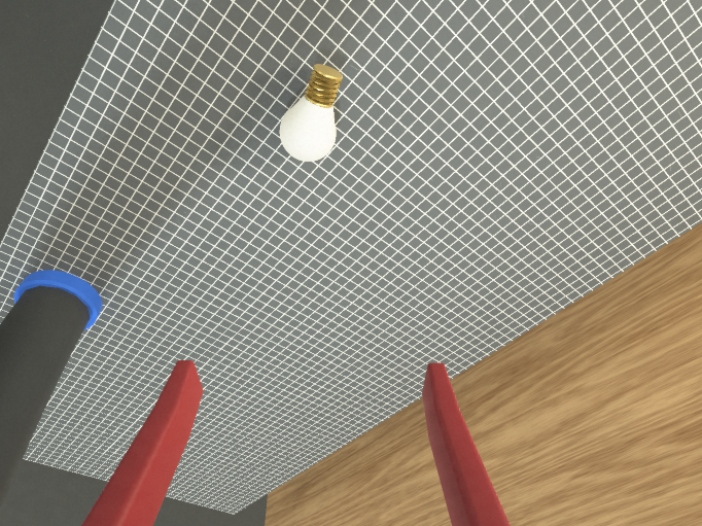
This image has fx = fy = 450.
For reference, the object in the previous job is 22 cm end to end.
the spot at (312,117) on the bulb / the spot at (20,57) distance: 129.6 cm
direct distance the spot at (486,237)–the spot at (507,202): 4.9 cm
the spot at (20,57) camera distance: 121.8 cm
